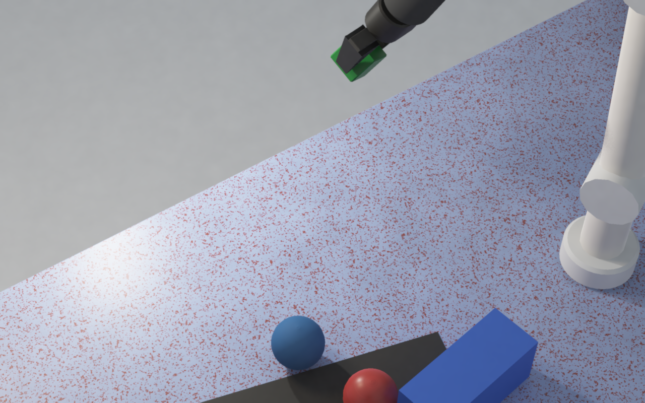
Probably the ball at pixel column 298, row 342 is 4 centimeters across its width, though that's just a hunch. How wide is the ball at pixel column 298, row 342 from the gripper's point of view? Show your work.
Distance ≈ 148.6 cm
Opposite edges: (271, 342), (324, 342)
Span in the image = 324 − 271 = 53 px
Focal length ≈ 1430 px
Actual span = distance × span in the image / focal length = 148.6 × 53 / 1430 = 5.5 cm
